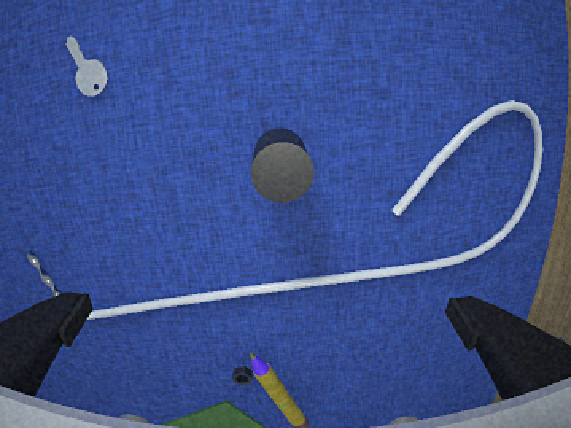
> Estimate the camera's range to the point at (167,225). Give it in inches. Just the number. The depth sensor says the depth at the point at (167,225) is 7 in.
7
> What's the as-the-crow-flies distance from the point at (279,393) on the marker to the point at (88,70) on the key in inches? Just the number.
9
